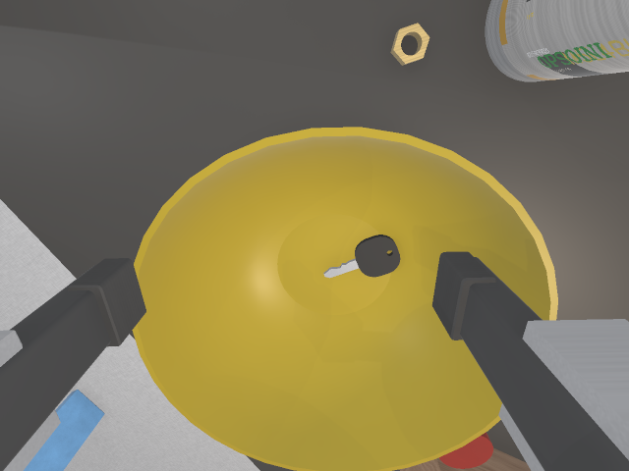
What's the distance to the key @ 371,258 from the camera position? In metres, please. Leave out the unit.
0.206

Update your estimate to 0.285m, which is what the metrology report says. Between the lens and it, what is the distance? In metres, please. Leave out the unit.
0.285

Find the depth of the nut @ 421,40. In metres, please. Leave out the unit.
0.221

